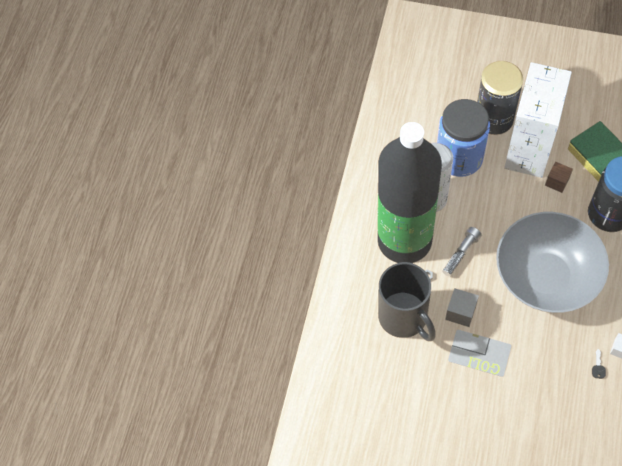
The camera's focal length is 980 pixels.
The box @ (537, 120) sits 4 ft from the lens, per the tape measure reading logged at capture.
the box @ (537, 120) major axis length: 0.5 ft
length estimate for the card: 0.2 ft
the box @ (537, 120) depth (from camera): 4 ft
